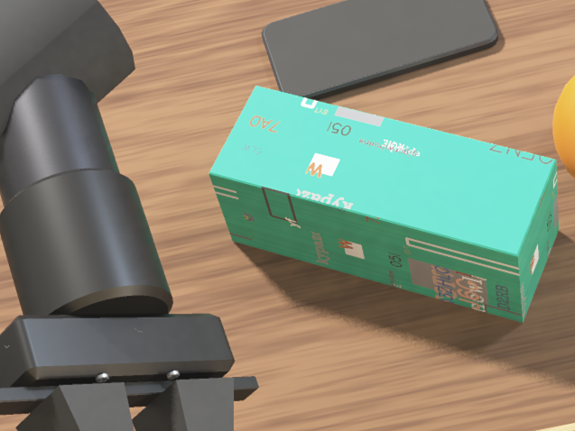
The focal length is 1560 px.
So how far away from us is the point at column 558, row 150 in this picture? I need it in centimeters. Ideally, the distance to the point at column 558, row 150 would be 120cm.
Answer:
87.4 cm
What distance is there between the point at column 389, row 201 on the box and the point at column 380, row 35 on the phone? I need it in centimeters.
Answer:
18.2 cm
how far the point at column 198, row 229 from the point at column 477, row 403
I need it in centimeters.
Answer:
20.3 cm
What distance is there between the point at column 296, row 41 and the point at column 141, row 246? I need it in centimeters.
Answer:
37.8 cm
